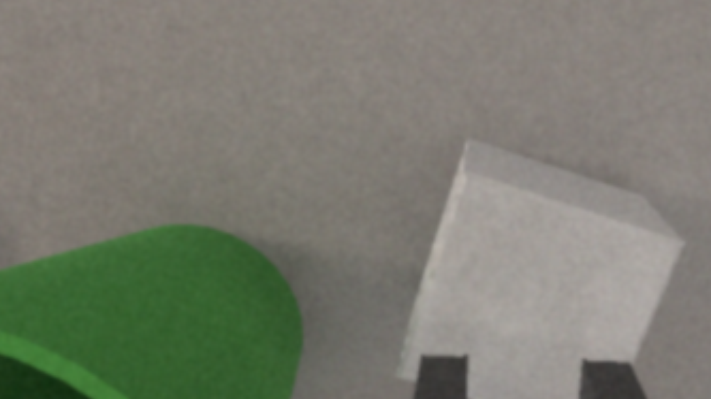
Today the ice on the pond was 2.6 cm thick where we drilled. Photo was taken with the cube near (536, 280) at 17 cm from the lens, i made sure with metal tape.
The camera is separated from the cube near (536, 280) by 17 cm.
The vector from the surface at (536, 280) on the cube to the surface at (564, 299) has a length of 0.8 cm.
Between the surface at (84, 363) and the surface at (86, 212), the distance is 12.6 cm.
